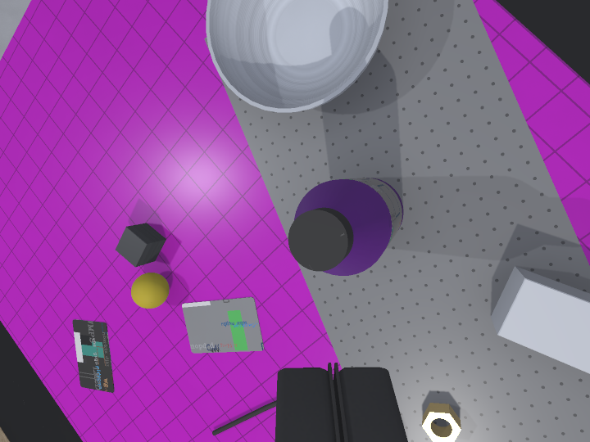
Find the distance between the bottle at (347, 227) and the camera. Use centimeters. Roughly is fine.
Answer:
18cm
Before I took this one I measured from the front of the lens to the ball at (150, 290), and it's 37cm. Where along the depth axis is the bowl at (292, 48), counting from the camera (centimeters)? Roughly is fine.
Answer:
32cm
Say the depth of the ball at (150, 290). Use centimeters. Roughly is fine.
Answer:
37cm
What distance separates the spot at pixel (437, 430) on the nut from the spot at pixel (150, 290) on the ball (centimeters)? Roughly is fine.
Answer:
29cm
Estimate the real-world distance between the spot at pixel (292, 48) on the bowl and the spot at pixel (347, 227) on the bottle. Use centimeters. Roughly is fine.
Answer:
21cm
